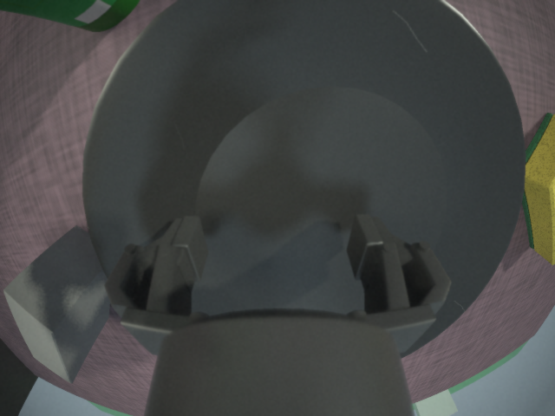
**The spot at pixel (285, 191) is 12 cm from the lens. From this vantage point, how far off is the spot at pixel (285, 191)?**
12 cm

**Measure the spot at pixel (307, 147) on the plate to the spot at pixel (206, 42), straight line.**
~6.6 cm

